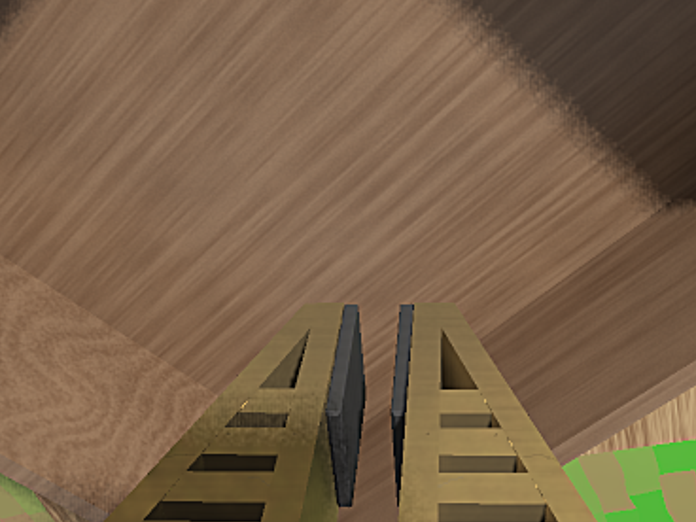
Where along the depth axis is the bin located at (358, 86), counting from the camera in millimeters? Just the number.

227

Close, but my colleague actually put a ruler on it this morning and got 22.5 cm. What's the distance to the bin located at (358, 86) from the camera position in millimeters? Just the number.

225

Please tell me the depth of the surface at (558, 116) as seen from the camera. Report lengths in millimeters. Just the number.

224

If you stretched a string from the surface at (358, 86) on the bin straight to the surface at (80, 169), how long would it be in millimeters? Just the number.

89

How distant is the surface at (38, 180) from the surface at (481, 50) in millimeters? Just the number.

139

